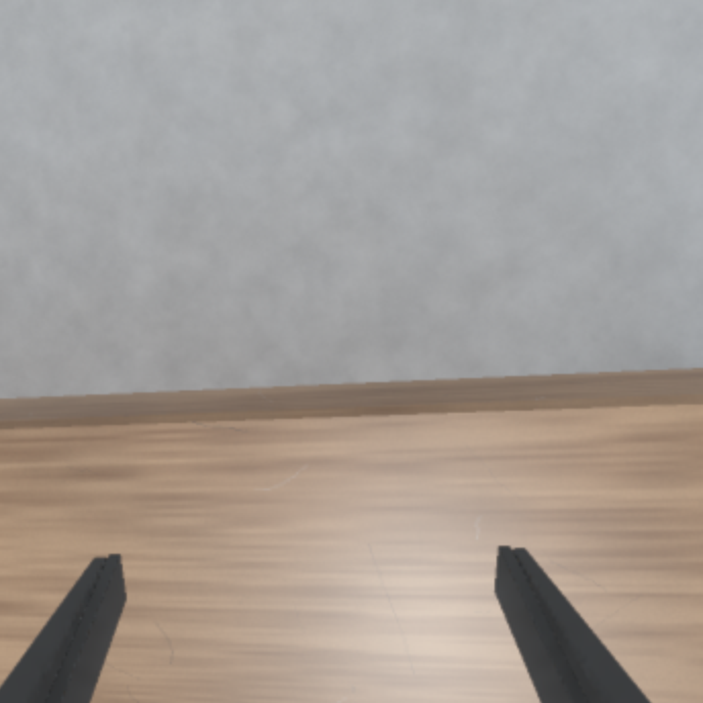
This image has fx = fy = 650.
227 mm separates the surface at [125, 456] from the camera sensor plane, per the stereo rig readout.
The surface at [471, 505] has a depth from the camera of 222 mm.
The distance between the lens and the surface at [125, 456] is 227 mm.
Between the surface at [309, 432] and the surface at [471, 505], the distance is 59 mm.
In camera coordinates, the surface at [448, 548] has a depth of 226 mm.
